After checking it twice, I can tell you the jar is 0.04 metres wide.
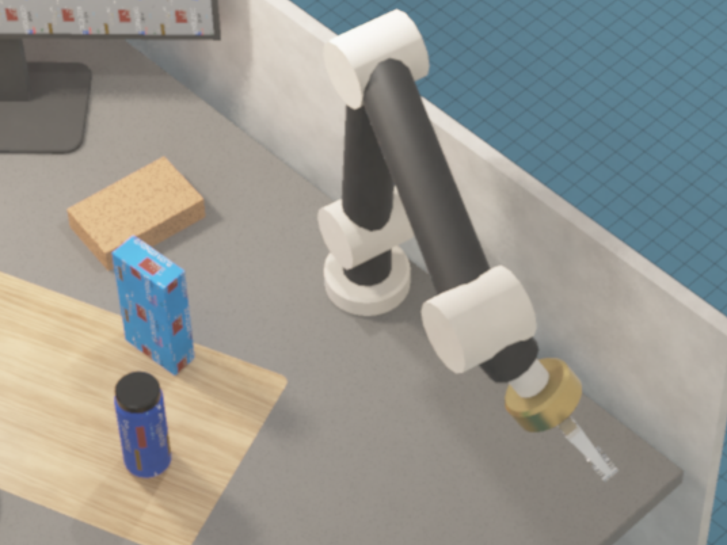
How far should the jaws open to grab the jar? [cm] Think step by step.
True span = 4.0 cm (from the question)
No estimate is needed, so the answer is 4.0 cm.
